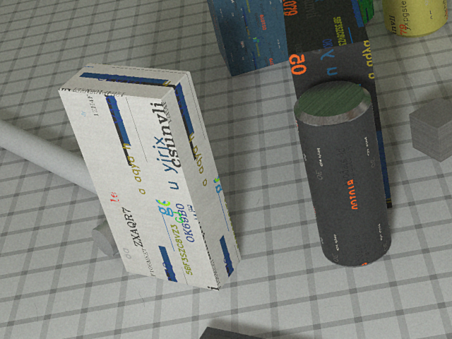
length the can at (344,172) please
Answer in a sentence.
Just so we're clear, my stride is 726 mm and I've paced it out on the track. The span of the can at (344,172) along its longest direction is 138 mm.
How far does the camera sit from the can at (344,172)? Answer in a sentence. The can at (344,172) is at a depth of 605 mm.
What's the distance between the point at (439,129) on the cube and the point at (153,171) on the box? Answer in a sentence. The 3D distance between the point at (439,129) on the cube and the point at (153,171) on the box comes to 248 mm.
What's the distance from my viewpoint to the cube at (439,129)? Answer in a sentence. The distance from the camera to the cube at (439,129) is 727 mm.
